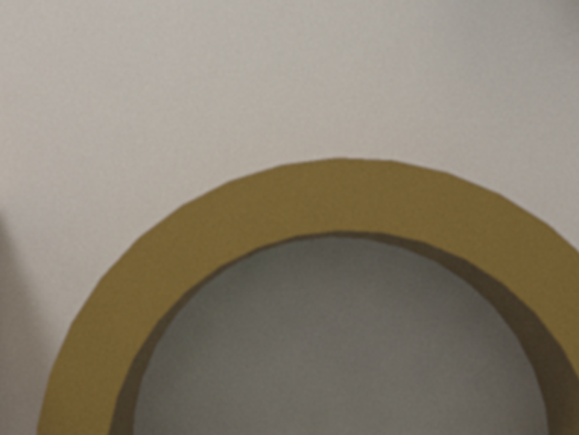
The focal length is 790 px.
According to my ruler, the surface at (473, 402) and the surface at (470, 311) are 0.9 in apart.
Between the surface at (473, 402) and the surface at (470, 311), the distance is 0.9 in.
